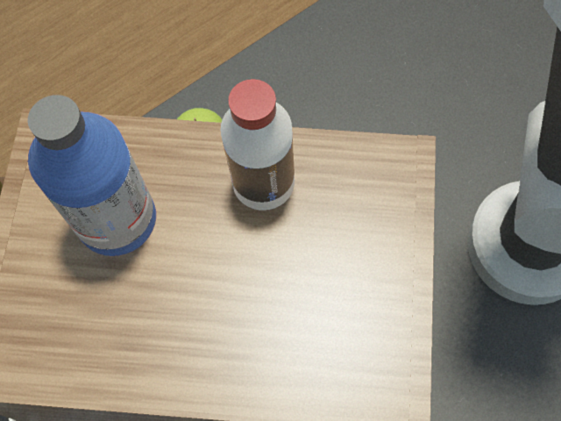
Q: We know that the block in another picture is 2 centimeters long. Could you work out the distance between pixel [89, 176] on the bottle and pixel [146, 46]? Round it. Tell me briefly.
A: Roughly 160 centimeters.
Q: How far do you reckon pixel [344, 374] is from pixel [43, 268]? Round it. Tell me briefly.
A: Around 24 centimeters, point to point.
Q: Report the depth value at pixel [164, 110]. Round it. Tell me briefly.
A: About 89 centimeters.
